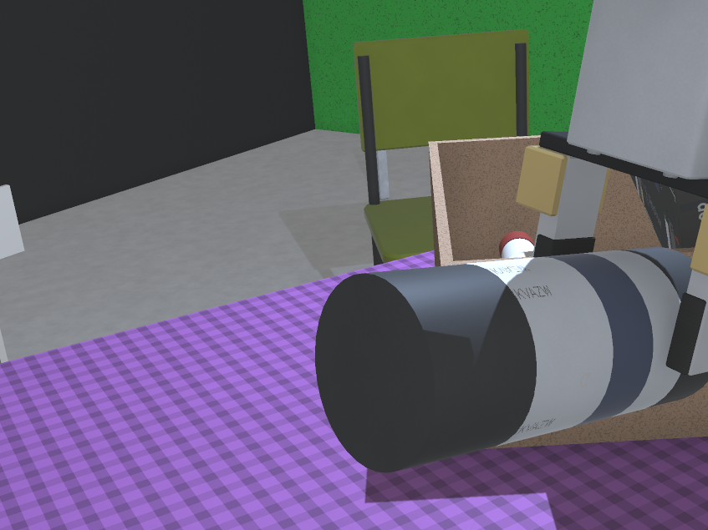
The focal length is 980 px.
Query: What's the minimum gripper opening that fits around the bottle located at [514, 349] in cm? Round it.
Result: 6 centimetres
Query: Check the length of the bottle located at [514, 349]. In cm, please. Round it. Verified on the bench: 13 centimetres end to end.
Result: 13 centimetres
